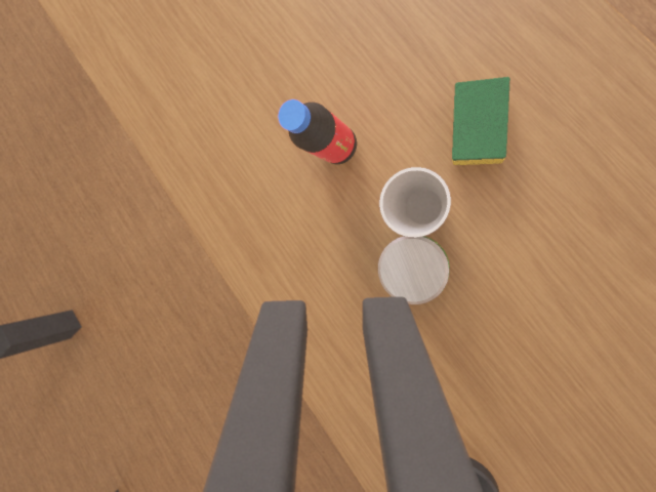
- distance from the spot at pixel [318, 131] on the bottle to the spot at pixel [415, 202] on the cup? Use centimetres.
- 15.9 cm.
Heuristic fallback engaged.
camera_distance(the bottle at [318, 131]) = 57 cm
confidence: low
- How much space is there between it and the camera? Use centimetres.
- 38.5 cm.
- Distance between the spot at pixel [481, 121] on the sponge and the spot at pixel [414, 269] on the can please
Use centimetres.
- 18.1 cm.
